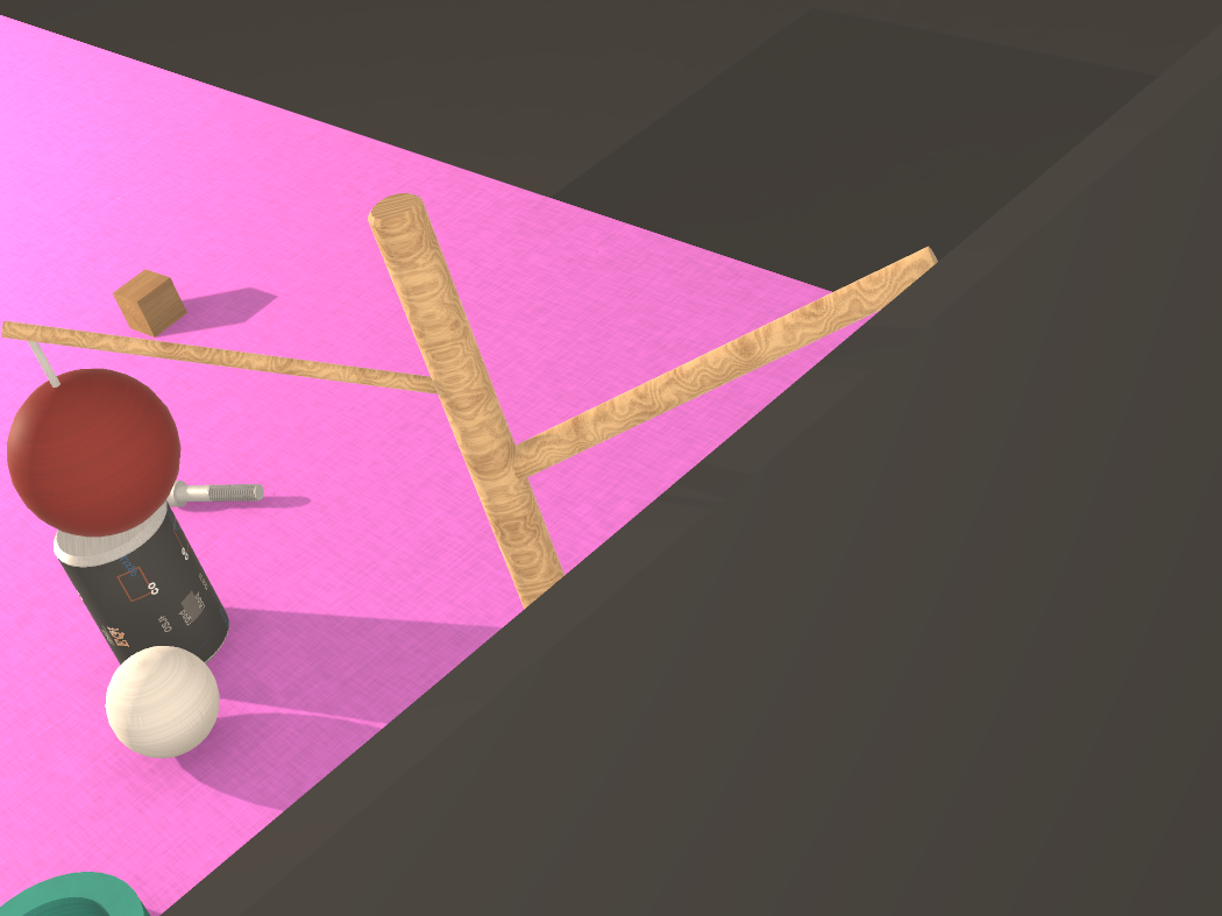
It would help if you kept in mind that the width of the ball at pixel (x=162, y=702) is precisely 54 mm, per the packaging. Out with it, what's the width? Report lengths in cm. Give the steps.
Real span = 5.4 cm (your figure)
No estimate is needed, so the answer is 5.4 cm.
